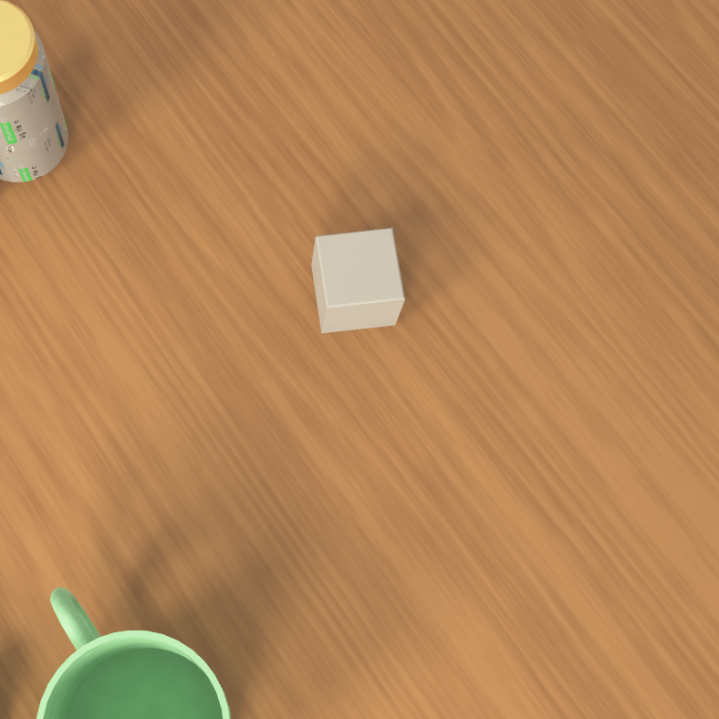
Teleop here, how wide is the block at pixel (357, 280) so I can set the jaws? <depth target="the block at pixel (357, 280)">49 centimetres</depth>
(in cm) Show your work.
Depth ~ 49.0 cm (as stated)
Edge pixels: (314, 285), (399, 275)
Span in the image = sqrt((399 - 314)**2 + (285 - 275)**2) = 86 px
Focal length ~ 1110 px
Real span = depth * span in the image / focal length = 49.0 * 86 / 1110 = 3.8 cm
